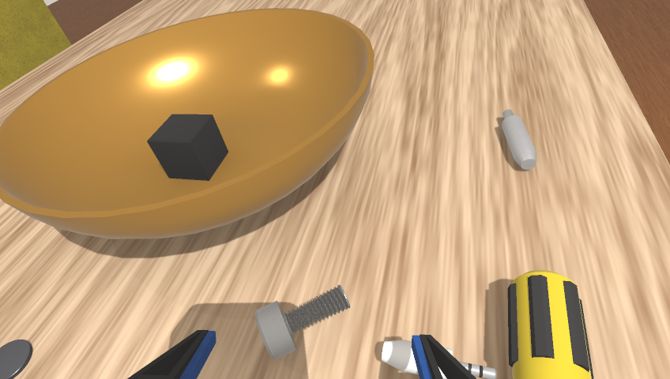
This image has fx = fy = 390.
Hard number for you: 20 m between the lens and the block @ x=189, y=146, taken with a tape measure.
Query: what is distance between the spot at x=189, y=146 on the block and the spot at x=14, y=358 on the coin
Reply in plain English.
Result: About 12 cm apart.
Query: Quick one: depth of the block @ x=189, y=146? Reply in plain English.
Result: That 20 m doesn't fit this picture. I'd estimate 20 cm.
